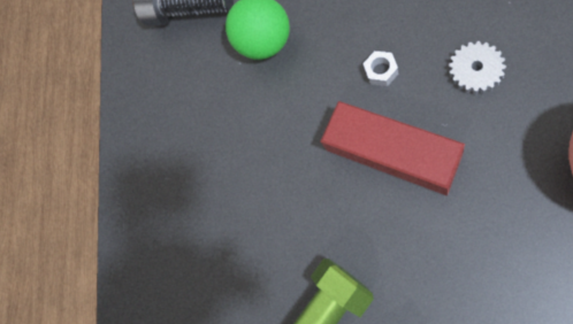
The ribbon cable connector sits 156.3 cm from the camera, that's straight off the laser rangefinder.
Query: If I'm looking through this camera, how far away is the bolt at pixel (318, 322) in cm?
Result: The depth is 28.7 cm.
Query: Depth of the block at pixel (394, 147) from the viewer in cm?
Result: I'd estimate 30.1 cm.
